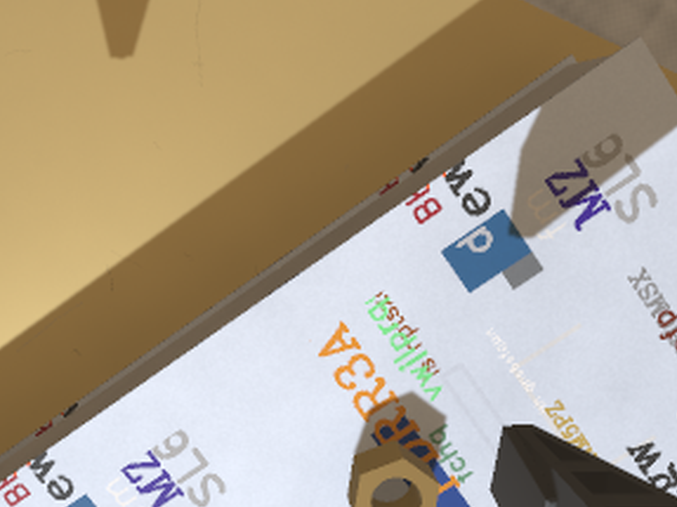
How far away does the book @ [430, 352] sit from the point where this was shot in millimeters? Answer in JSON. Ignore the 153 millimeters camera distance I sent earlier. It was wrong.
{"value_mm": 141}
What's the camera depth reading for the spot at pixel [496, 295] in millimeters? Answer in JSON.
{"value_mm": 140}
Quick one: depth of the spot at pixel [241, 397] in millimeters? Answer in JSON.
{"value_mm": 136}
